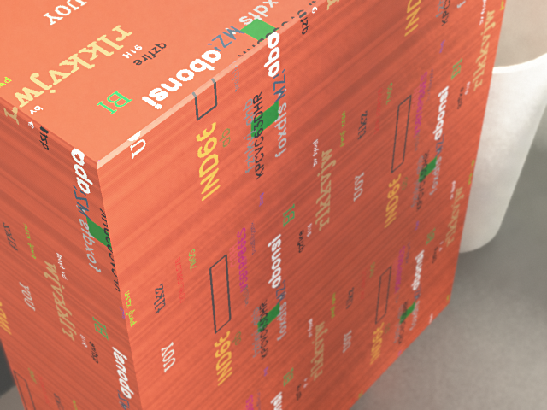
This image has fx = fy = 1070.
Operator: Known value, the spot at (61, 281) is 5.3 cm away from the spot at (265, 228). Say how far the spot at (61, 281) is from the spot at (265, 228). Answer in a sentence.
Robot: The segment joining the spot at (61, 281) and the spot at (265, 228) has a length of 5.3 cm.
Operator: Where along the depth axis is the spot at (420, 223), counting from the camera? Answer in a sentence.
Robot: The camera sees the spot at (420, 223) at a depth of 36.1 cm.
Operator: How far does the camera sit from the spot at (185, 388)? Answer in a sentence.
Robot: Measured from the camera, the spot at (185, 388) is 28.3 cm away.
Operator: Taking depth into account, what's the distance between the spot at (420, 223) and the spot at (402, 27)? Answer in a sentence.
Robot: A string stretched from the spot at (420, 223) to the spot at (402, 27) would measure 10 cm.
